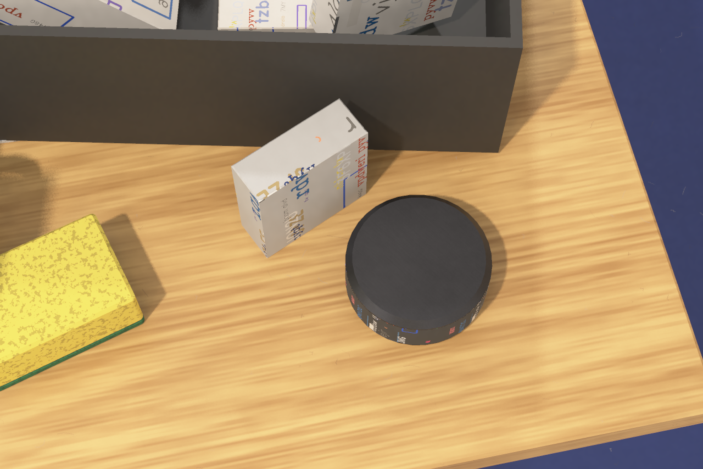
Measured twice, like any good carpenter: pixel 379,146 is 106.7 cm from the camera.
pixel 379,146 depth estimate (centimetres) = 106.7
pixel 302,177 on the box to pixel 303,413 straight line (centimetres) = 18.6
